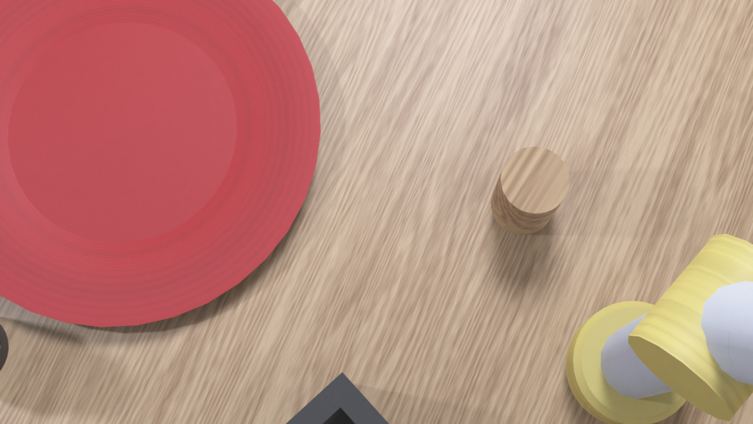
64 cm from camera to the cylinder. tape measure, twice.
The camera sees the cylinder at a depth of 64 cm.
